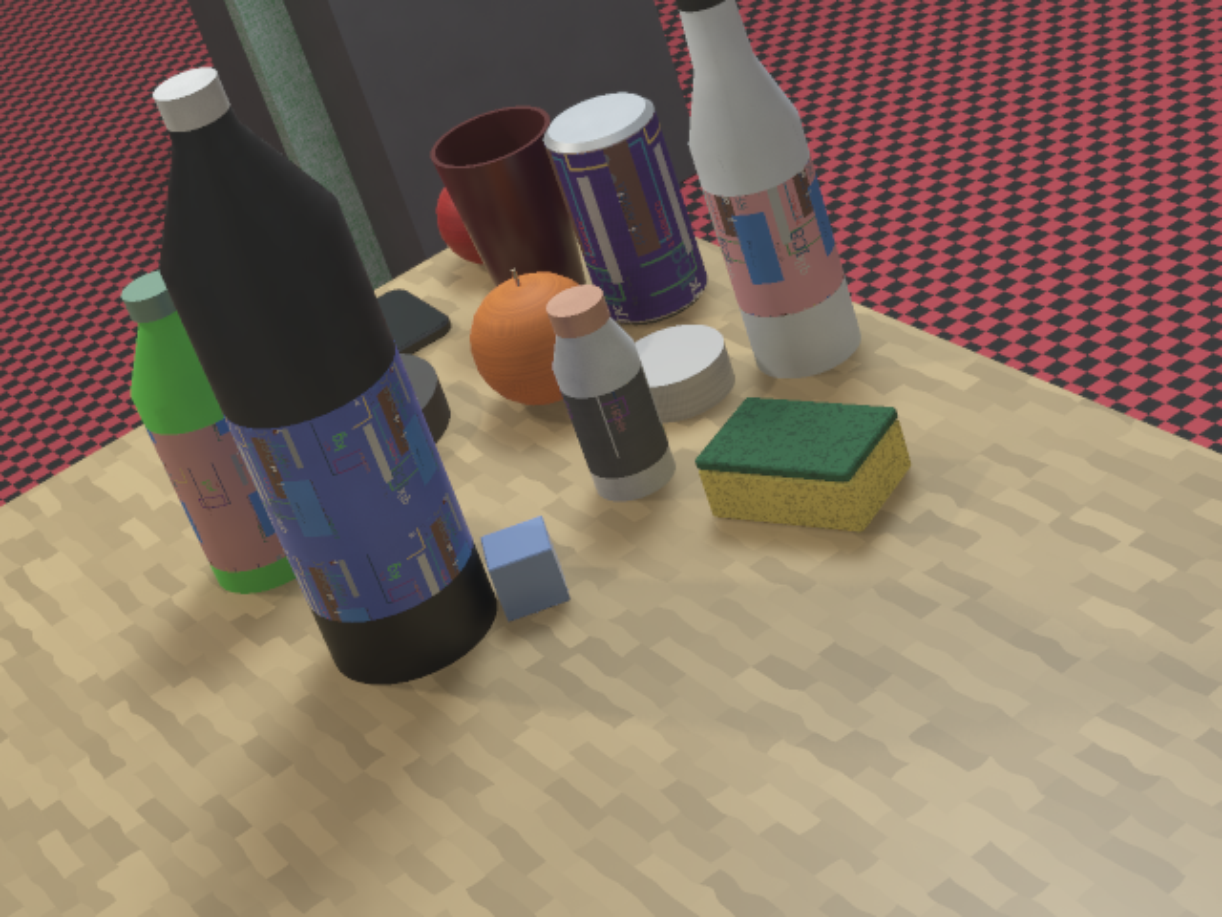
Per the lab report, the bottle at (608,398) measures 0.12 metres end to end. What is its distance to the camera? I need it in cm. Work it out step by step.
Real size = 12.0 cm (given)
Endpoints: (569, 288), (643, 495)
Size in pixels = √((643 - 569)² + (495 - 288)²) = 220 px
Focal length ≈ 2480 px
Distance = focal length · real size / size in pixels = 2480 · 12.0 / 220 = 135.3 cm
